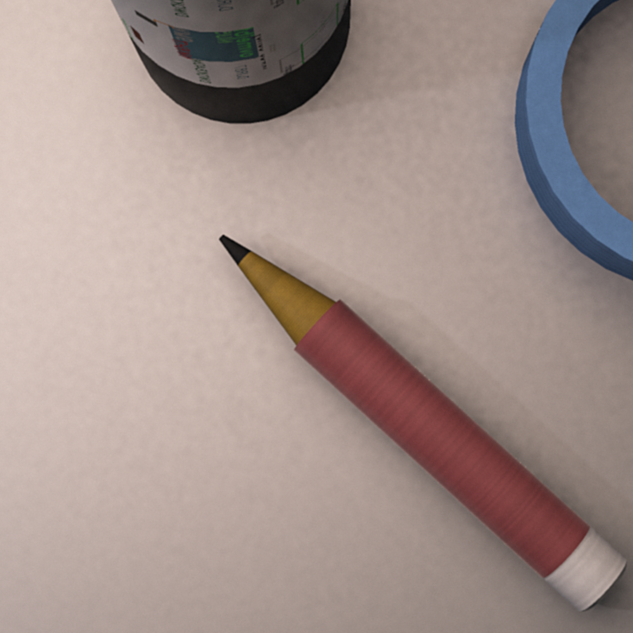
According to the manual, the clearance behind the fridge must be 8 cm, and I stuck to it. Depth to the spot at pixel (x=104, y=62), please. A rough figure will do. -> 40 cm
